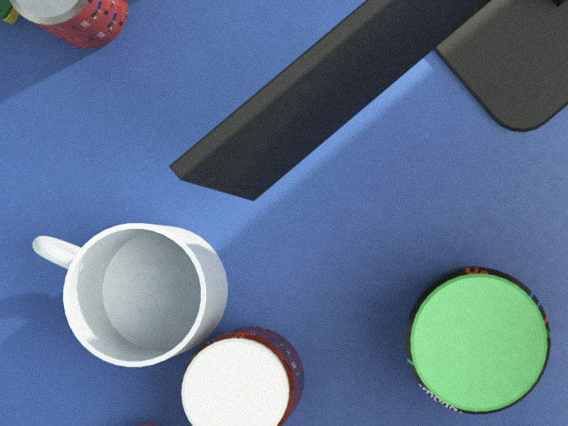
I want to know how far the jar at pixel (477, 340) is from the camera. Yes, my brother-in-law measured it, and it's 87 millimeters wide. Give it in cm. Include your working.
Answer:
Physical size ≈ 8.7 cm, as given
Opposite edges: (409, 318), (546, 363)
Size in pixels = sqrt((546 - 409)^2 + (363 - 318)^2) = 144 px
Focal length ≈ 1720 px
Distance from the camera = focal length * physical size / size in pixels = 1720 * 8.7 / 144 = 103.9 cm
